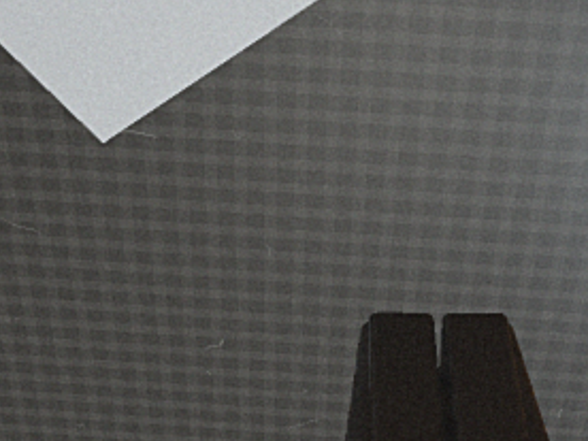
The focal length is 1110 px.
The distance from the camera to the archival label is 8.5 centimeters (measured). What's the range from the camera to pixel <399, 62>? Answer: Roughly 31.1 centimeters from the viewpoint.
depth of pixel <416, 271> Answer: It's roughly 35.8 centimeters from the lens.
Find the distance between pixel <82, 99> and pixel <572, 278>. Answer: Close to 16.3 centimeters.
